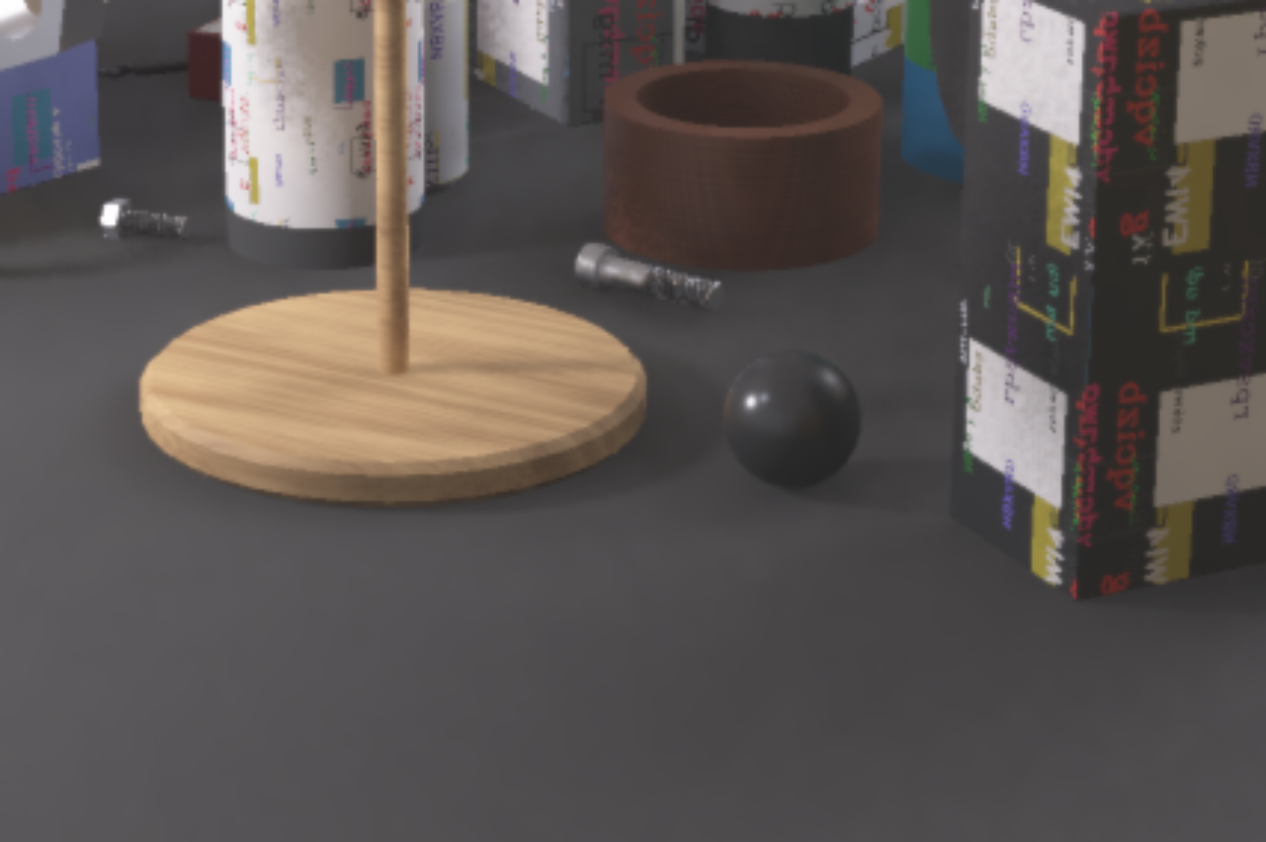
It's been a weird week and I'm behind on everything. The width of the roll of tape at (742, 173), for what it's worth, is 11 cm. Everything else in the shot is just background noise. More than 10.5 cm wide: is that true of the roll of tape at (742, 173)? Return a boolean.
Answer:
True
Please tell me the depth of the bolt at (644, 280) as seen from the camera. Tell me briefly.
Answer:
132.2 cm from the camera.
